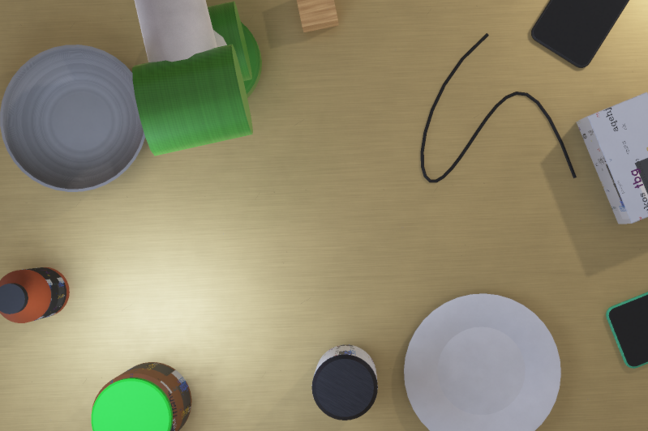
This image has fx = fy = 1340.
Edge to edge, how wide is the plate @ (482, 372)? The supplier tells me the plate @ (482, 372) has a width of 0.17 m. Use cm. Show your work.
Physical span = 17.0 cm, as given
Answer: 17.0 cm
